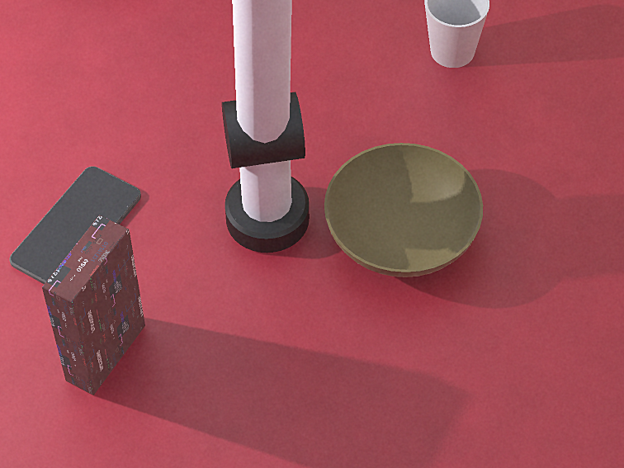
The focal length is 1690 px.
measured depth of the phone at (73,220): 6.1 feet
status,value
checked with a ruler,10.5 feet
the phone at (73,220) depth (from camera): 10.5 feet
